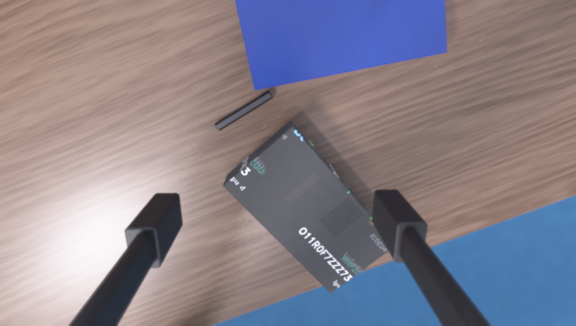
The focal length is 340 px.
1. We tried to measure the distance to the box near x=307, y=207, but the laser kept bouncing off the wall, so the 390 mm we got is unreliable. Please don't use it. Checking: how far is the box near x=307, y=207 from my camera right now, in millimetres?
319
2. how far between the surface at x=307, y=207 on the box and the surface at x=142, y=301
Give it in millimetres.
226
